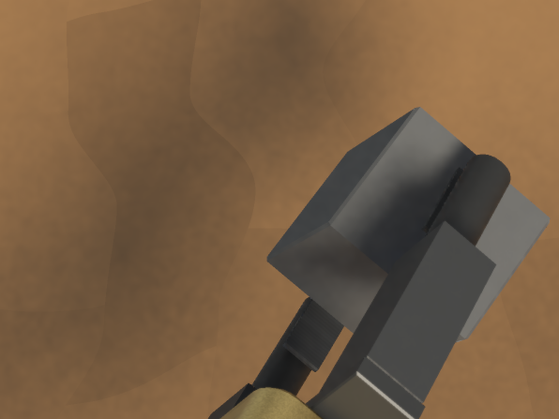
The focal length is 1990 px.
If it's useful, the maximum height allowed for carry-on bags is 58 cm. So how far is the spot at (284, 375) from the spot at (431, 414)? Approximately 14.8 cm.
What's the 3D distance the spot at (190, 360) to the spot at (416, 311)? Approximately 27.8 cm.
